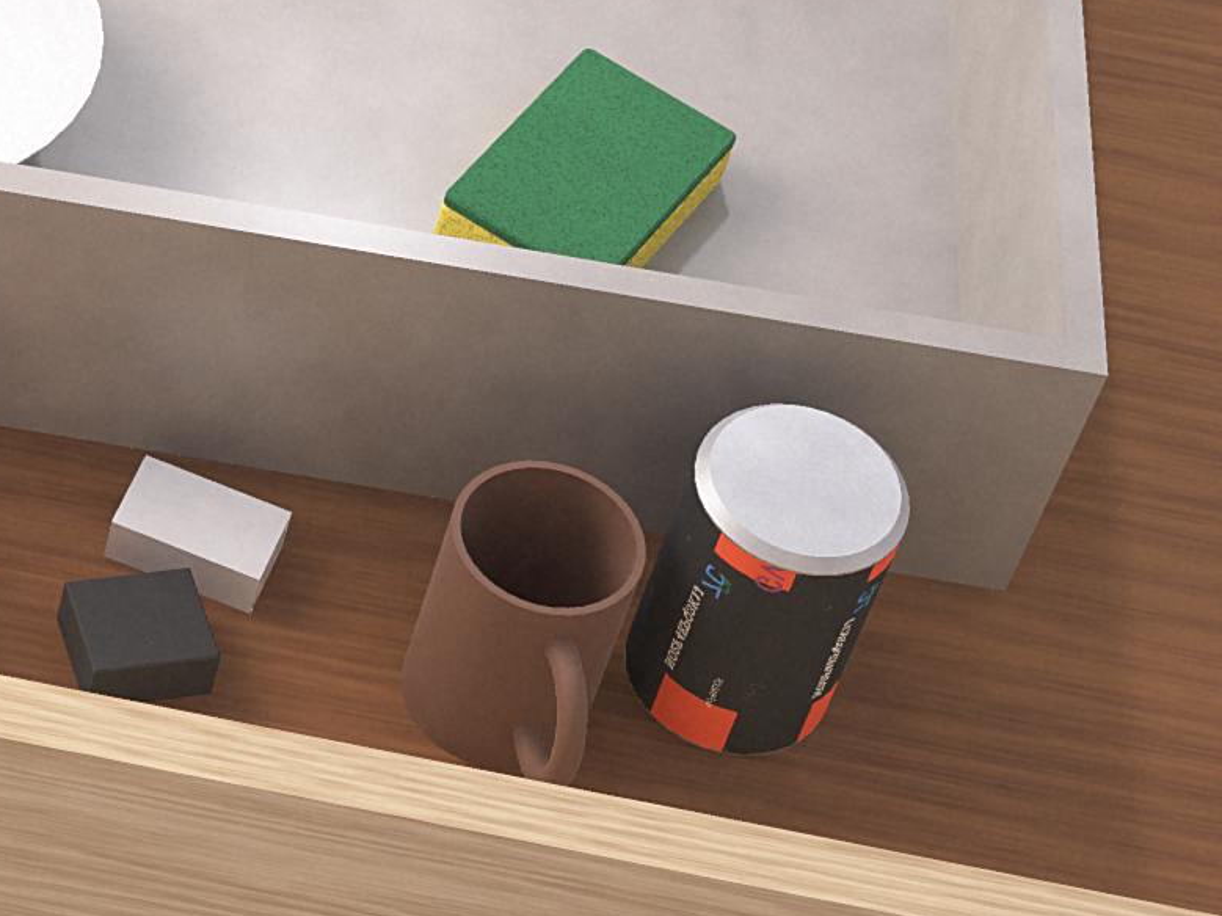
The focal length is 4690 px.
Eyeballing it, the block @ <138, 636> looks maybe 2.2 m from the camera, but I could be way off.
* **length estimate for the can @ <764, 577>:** 0.13 m
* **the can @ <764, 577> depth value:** 1.56 m
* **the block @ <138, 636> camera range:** 1.6 m
